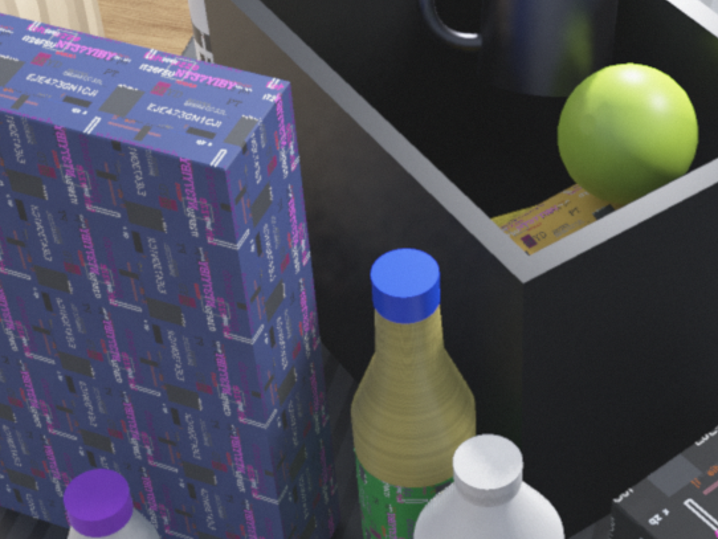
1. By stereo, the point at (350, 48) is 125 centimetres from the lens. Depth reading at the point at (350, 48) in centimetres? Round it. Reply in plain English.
Along the camera's viewing axis, the point at (350, 48) is 125 centimetres out.
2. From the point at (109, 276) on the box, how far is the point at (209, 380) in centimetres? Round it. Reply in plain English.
A string stretched from the point at (109, 276) on the box to the point at (209, 380) would measure 8 centimetres.
